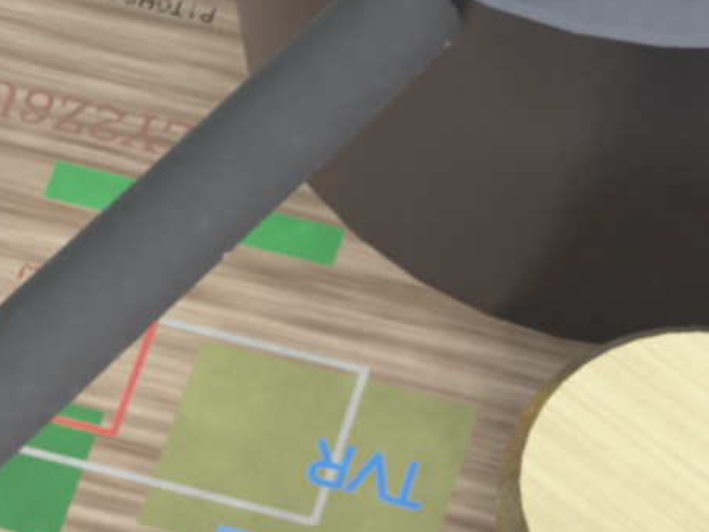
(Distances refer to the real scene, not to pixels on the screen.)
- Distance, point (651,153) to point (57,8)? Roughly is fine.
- The segment joining point (651,153) and point (57,8) has a length of 17 centimetres.
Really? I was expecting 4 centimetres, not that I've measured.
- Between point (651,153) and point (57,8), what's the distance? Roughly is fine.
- Point (651,153) and point (57,8) are 17 centimetres apart.
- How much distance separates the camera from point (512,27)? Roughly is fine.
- Measured from the camera, point (512,27) is 95 centimetres away.
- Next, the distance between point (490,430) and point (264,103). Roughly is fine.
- The direct distance between point (490,430) and point (264,103) works out to 13 centimetres.
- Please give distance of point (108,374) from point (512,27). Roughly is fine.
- The straight-line distance between point (108,374) and point (512,27) is 14 centimetres.
